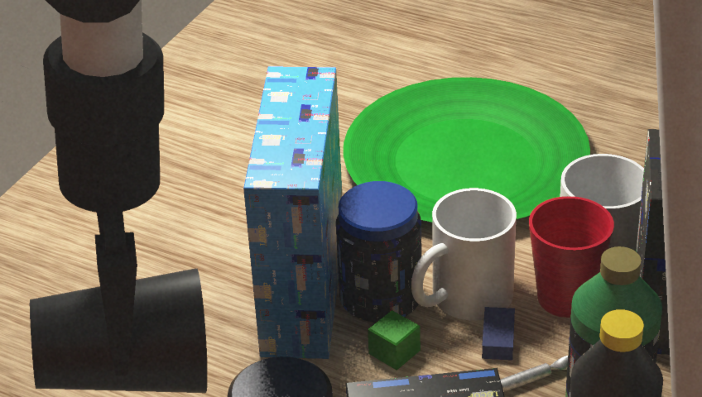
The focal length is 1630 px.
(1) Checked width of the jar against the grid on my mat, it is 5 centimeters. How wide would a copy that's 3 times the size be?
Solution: 15 centimeters.
